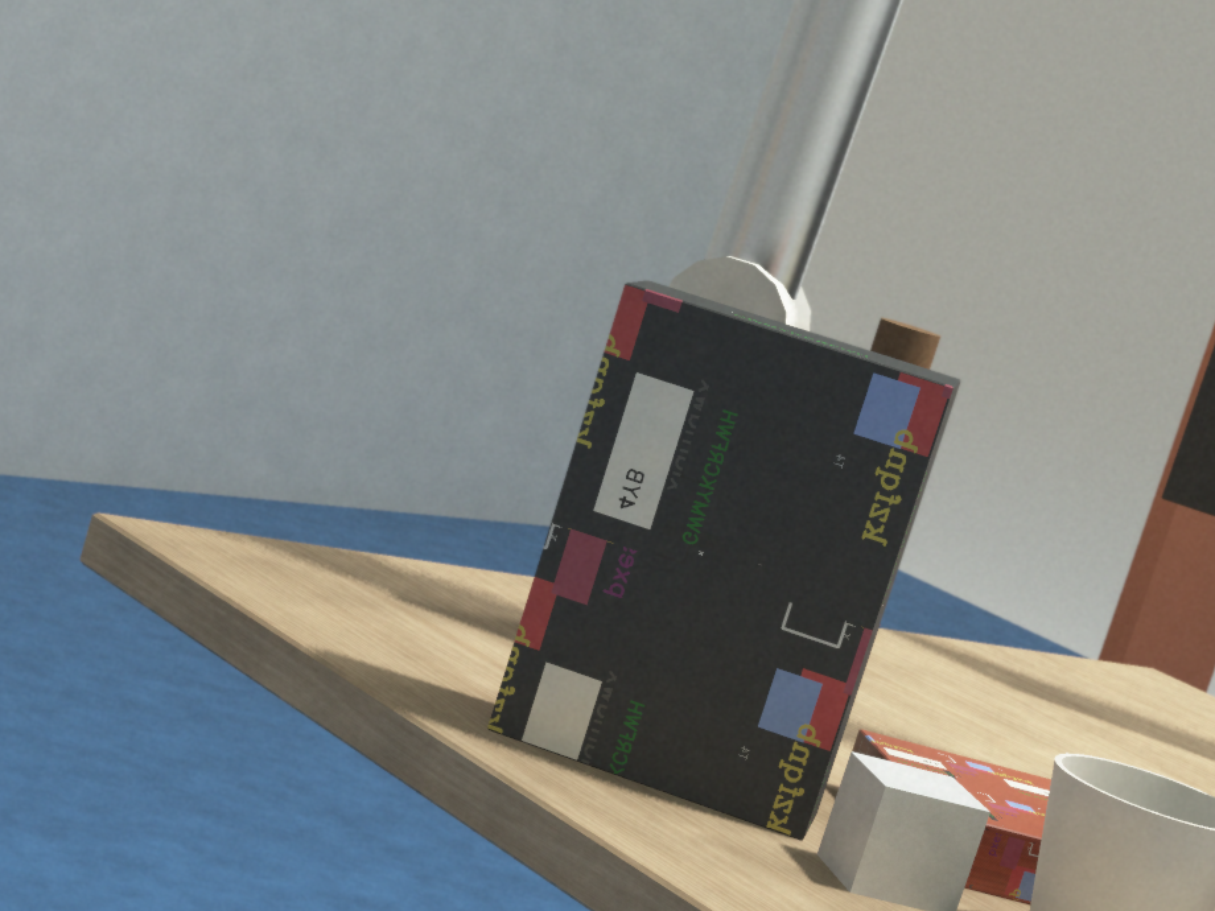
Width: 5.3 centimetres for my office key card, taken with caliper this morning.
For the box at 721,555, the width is 15.6 centimetres.
